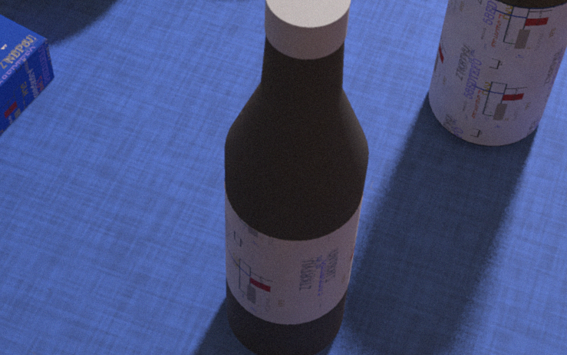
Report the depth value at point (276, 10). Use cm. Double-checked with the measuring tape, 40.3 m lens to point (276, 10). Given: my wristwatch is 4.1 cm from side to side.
Roughly 40.3 cm. The 40.3 m figure must have the wrong number or unit.

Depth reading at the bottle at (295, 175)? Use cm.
Approx. 45.7 cm

